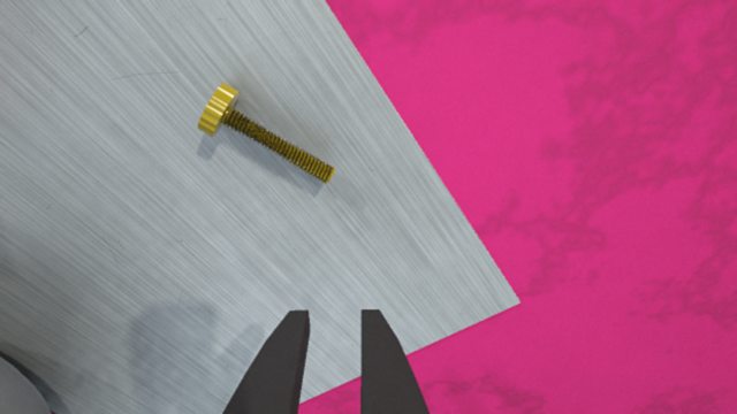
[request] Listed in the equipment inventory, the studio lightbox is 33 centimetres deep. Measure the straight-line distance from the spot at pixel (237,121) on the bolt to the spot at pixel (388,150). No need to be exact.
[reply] roughly 6 centimetres
